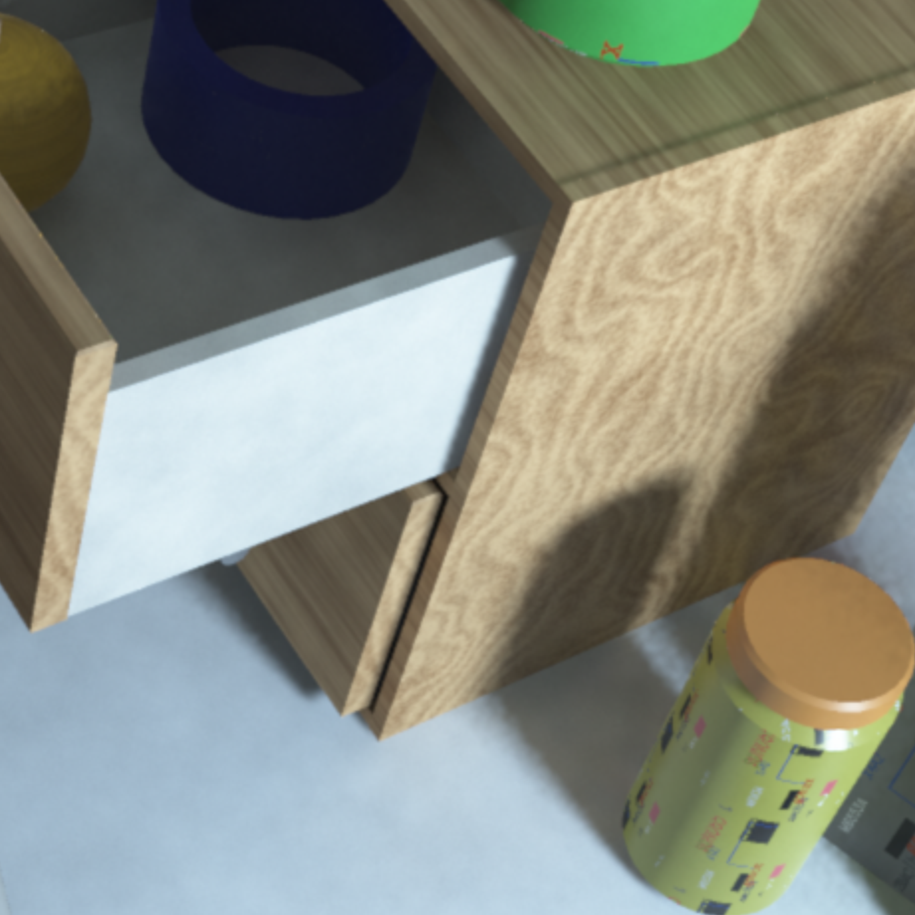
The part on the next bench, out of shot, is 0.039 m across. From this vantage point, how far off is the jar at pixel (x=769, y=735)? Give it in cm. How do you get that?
Physical size ≈ 6.3 cm
Endpoints: (680, 692), (854, 782)
Size in the image = √((854 - 680)² + (782 - 692)²) = 196 px
Focal length ≈ 2580 px
Distance from the camera = focal length × physical size / size in the image = 2580 × 6.3 / 196 = 82.9 cm
